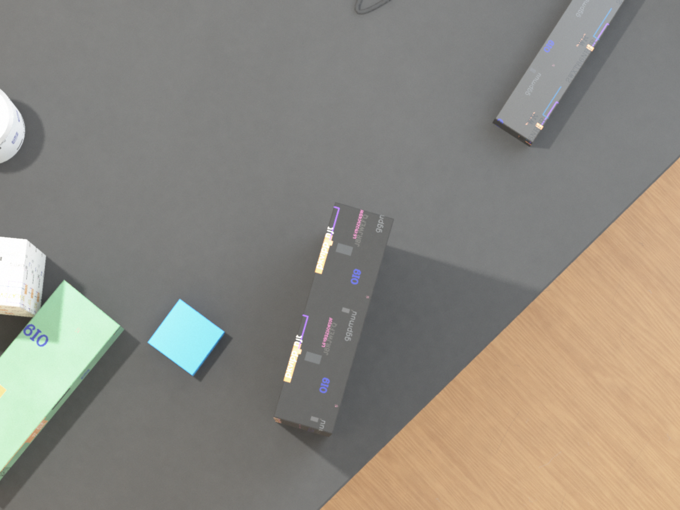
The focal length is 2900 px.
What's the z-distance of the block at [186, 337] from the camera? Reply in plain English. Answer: The range from the camera to the block at [186, 337] is 277 cm.
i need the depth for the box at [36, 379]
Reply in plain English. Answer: The box at [36, 379] has a depth from the camera of 273 cm.
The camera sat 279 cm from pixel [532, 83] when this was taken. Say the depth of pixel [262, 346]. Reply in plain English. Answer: In camera coordinates, pixel [262, 346] has a depth of 281 cm.
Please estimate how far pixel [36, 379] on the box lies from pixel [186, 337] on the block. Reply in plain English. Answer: As the crow flies, pixel [36, 379] on the box to pixel [186, 337] on the block is 15 cm.
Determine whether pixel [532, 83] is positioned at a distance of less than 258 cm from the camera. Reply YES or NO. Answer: NO
